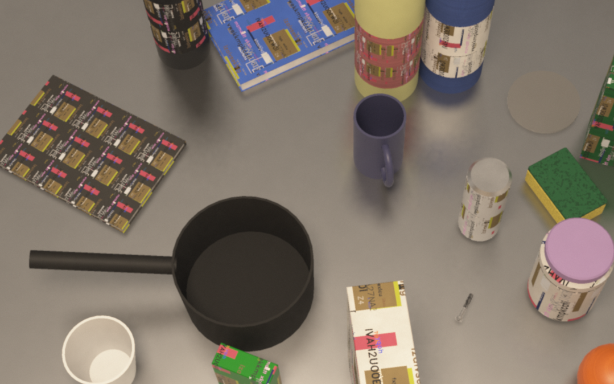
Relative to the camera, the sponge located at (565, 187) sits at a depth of 140 cm.
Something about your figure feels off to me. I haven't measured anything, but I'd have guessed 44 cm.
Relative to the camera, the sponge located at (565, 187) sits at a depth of 140 cm.
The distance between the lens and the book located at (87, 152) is 147 cm.
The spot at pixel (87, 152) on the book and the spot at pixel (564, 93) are 65 cm apart.
